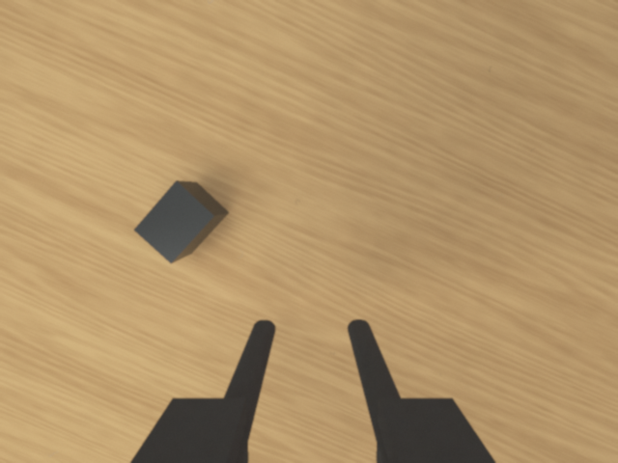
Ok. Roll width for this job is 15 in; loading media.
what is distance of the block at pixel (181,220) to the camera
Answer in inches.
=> around 5.9 in
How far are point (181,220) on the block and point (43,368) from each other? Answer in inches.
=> around 6.2 in
